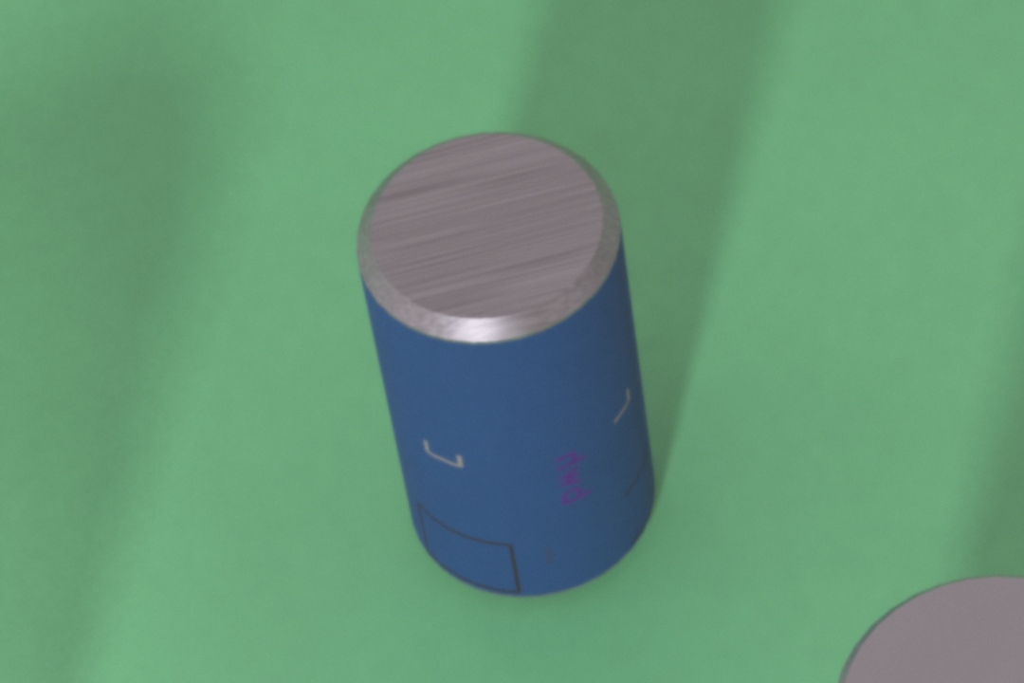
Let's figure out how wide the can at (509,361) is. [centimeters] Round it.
6 centimeters
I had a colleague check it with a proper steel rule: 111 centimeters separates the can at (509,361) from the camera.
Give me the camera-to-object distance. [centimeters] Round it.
111 centimeters
